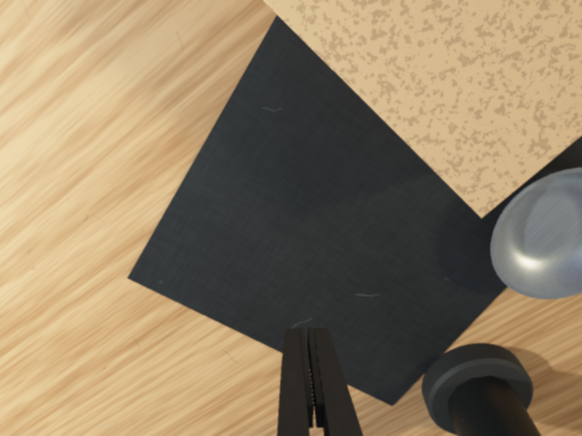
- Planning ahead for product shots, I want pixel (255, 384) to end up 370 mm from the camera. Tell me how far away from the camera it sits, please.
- 435 mm
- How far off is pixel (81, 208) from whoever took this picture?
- 359 mm
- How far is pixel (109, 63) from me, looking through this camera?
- 316 mm
